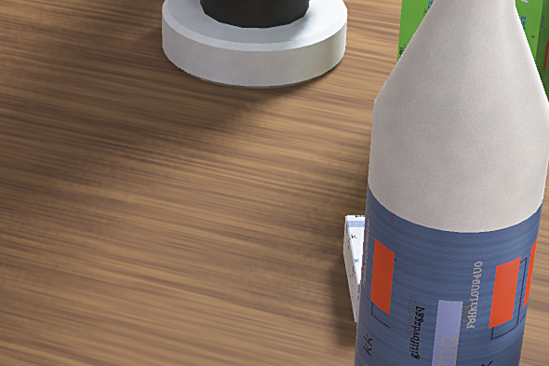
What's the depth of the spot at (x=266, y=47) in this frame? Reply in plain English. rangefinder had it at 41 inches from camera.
The camera sees the spot at (x=266, y=47) at a depth of 41 inches.
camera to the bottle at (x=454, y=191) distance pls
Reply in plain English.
The camera is separated from the bottle at (x=454, y=191) by 24.6 inches.
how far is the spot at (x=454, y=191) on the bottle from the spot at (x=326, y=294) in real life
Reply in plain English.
The spot at (x=454, y=191) on the bottle and the spot at (x=326, y=294) are 9.4 inches apart.
